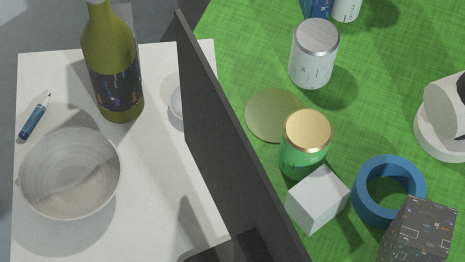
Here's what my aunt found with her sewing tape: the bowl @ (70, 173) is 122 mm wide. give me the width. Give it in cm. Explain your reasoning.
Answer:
True size = 12.2 cm (from the question)
So the width is 12.2 cm.
